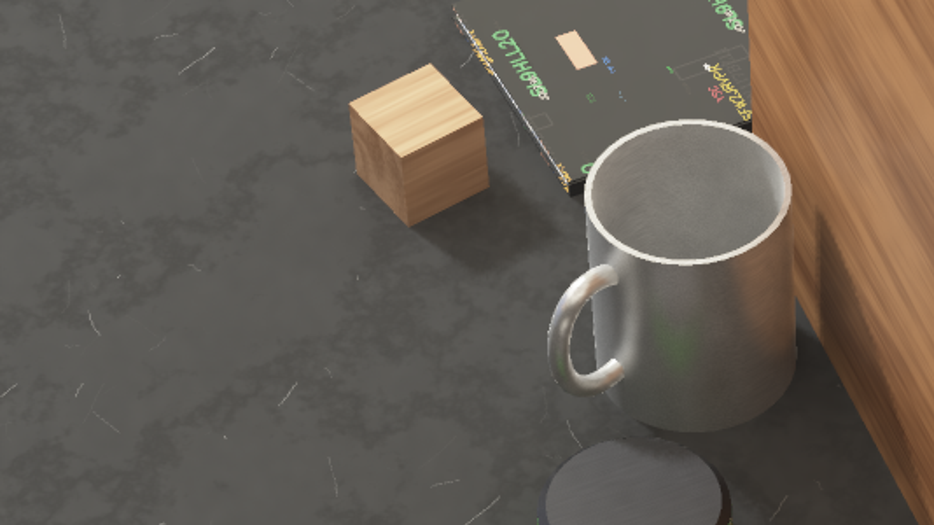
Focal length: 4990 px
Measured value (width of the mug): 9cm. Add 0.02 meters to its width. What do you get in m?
0.11 meters

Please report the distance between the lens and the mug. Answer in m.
2.05 meters

